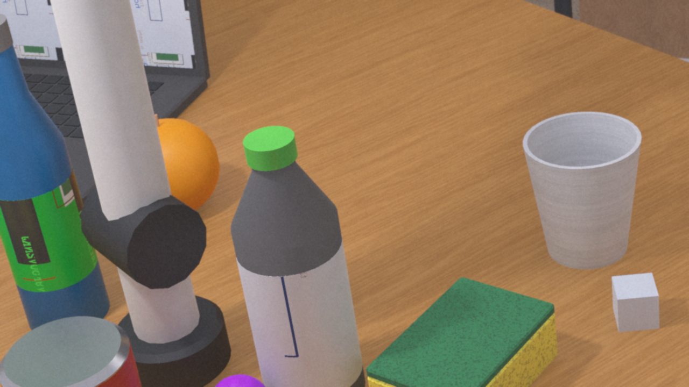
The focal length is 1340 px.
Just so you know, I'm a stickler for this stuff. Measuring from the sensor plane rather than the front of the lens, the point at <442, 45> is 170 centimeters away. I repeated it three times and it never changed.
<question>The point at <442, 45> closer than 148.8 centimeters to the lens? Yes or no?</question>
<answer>No</answer>
